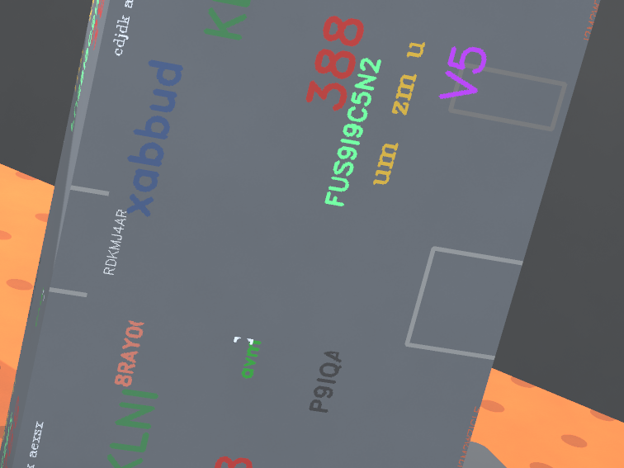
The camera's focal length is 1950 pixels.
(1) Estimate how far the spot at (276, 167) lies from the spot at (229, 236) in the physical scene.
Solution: around 3.4 centimeters
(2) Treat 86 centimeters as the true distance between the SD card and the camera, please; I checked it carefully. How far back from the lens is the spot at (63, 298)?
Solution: around 78 centimeters
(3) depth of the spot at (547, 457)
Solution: around 101.4 centimeters
